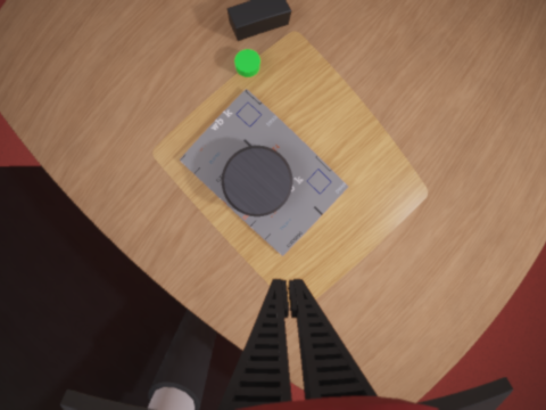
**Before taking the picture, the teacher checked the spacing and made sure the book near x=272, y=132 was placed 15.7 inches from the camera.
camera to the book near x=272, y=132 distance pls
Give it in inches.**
15.7 inches

